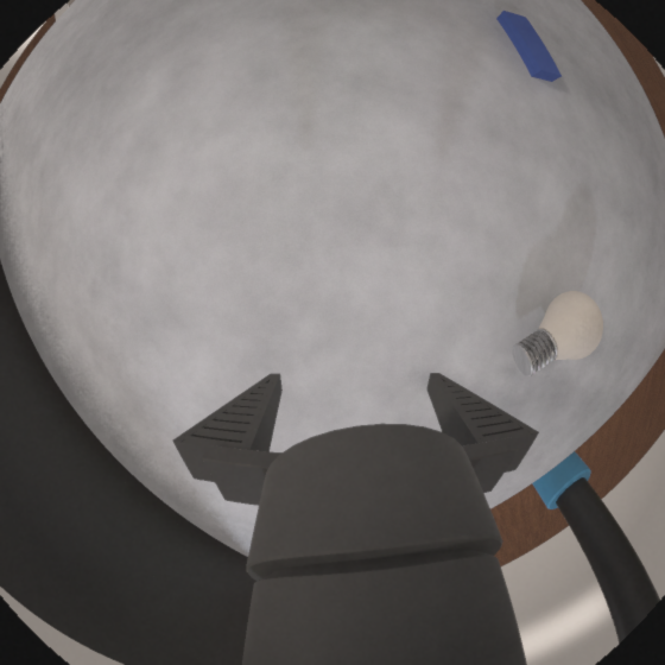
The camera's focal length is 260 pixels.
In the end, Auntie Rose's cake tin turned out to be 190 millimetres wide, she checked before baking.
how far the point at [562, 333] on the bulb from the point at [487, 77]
193 millimetres.

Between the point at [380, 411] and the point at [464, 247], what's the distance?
131 millimetres.

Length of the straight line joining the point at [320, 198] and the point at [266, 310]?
77 millimetres.

